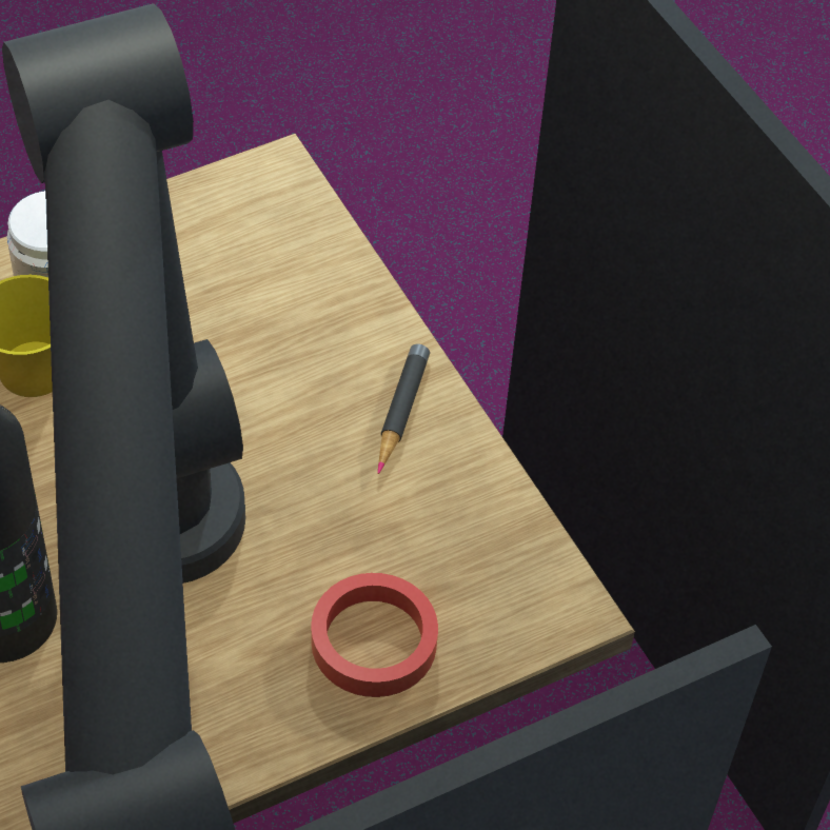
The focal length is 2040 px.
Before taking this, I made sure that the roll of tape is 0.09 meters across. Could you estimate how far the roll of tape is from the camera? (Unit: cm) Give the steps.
Physical size = 9.0 cm (as stated)
Endpoints: (311, 635), (437, 635)
Apparent size = 437 − 311 = 126 px
Distance = focal length × physical size / apparent size = 2040 × 9.0 / 126 = 145.7 cm
